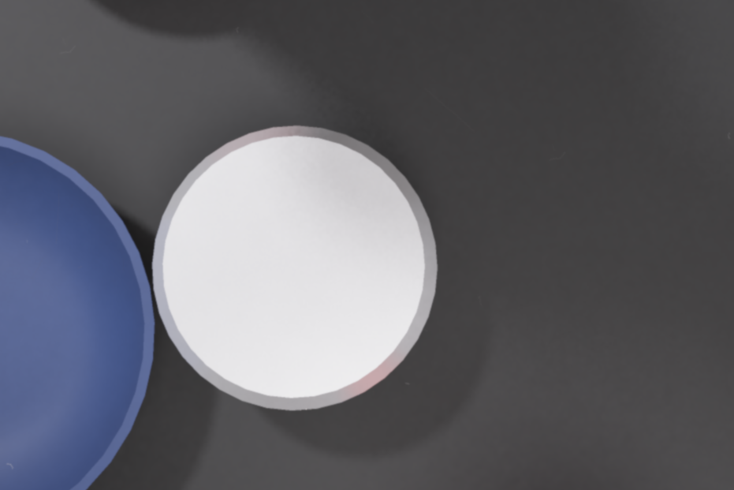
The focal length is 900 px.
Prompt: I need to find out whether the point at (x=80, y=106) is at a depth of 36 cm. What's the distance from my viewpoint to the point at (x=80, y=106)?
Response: 30.6 cm

